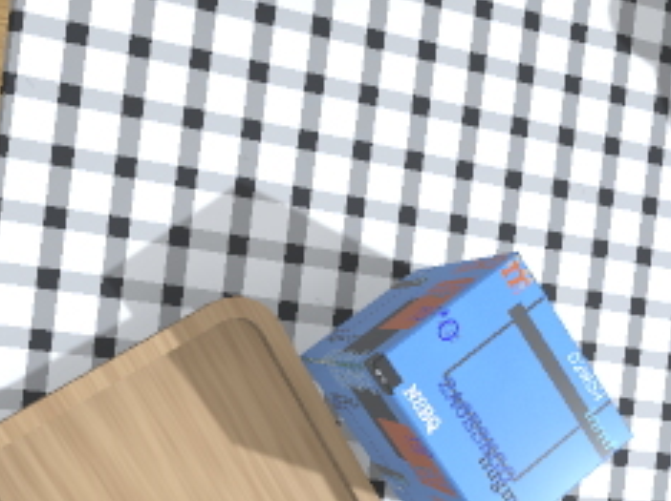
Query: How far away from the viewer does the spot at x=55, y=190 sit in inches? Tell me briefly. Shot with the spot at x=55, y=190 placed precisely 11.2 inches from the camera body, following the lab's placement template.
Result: Along the camera's viewing axis, the spot at x=55, y=190 is 11.2 inches out.
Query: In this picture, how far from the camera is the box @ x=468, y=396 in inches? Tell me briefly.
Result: The range from the camera to the box @ x=468, y=396 is 9.2 inches.
